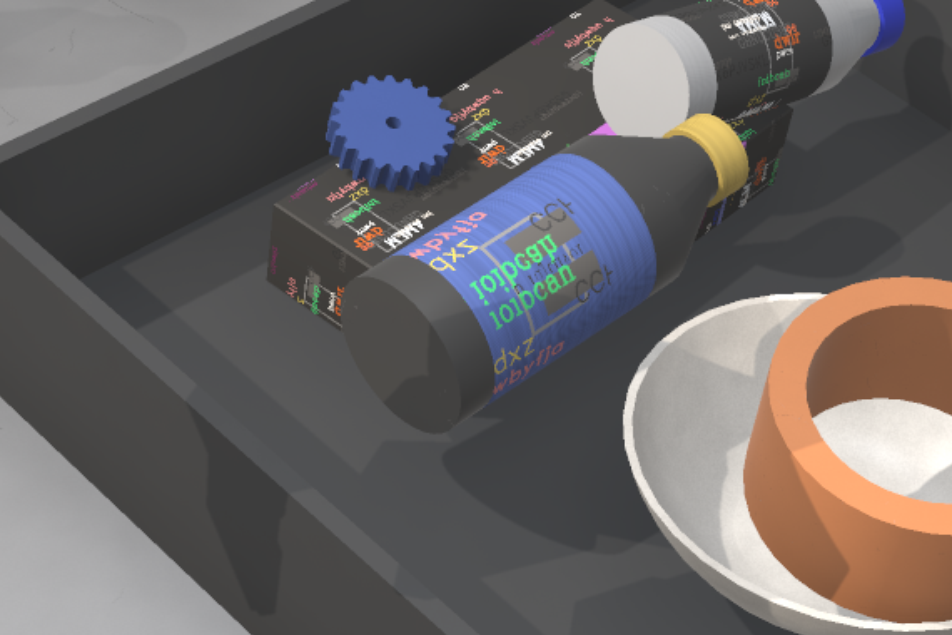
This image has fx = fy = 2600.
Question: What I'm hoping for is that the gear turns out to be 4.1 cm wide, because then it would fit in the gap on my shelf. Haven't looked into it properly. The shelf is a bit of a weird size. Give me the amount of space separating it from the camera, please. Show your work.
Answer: Real size ≈ 4.5 cm
Edge pixels: (330, 121), (451, 145)
Apparent size = √((451 − 330)² + (145 − 121)²) = 123 px
Distance = focal length × real size ÷ apparent size = 2600 × 4.5 ÷ 123 = 95.1 cm
